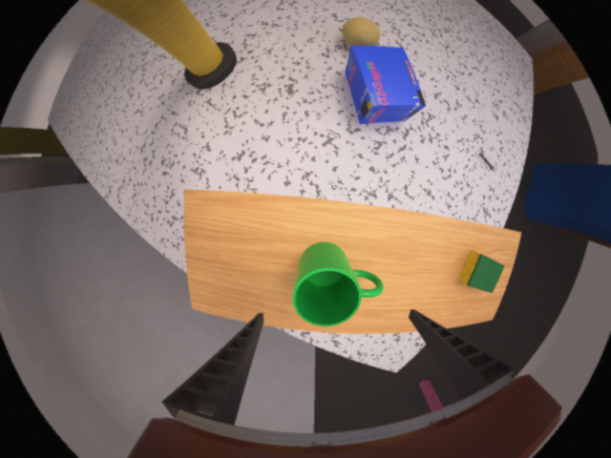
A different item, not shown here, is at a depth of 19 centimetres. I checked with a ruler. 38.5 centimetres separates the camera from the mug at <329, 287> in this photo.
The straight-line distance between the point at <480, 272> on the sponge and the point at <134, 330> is 118.2 centimetres.
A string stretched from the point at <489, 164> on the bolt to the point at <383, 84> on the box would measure 34.2 centimetres.
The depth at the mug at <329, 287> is 38.5 centimetres.
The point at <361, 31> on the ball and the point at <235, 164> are 36.7 centimetres apart.
